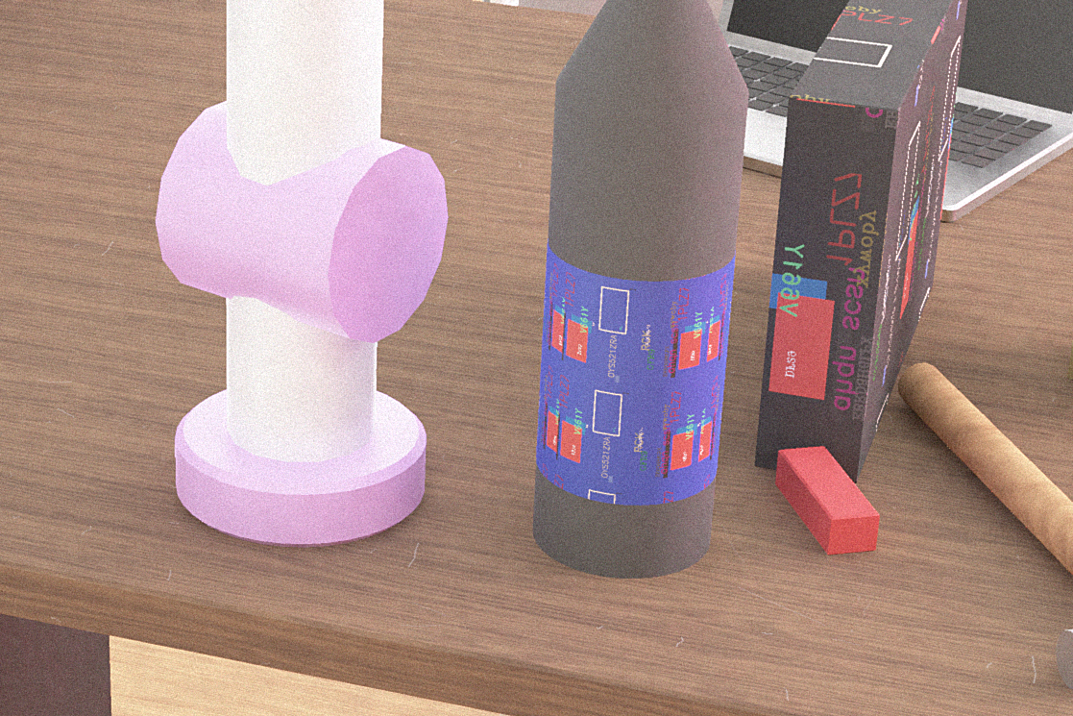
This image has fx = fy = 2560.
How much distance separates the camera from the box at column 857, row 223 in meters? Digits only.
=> 1.27
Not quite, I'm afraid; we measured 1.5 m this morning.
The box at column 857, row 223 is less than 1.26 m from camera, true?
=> No
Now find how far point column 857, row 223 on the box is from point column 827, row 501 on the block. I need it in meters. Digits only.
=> 0.16
